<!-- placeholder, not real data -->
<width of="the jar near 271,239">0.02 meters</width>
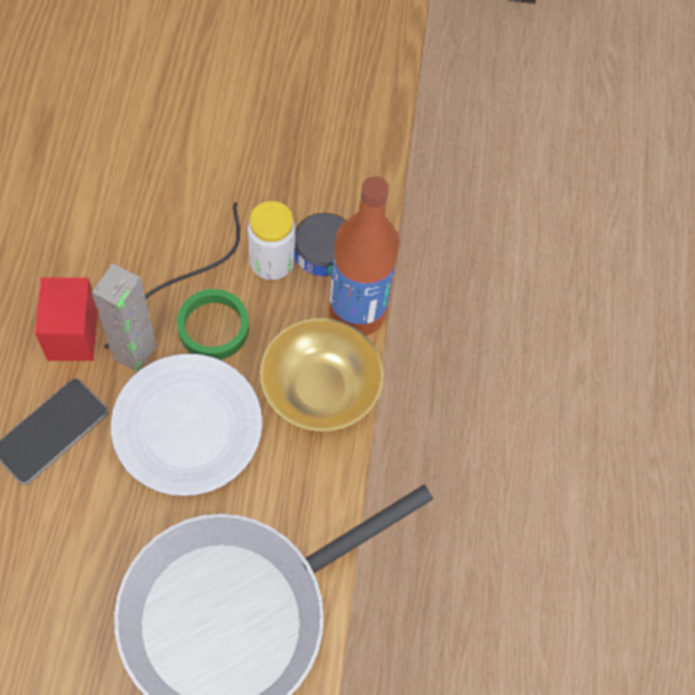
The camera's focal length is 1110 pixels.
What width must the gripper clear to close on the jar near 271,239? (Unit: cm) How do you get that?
Distance from the camera ≈ 142.8 cm
Edges: (249, 240), (293, 240)
Apparent size = 293 - 249 = 44 px
True size = distance from the camera × apparent size / focal length = 142.8 × 44 / 1110 = 5.7 cm
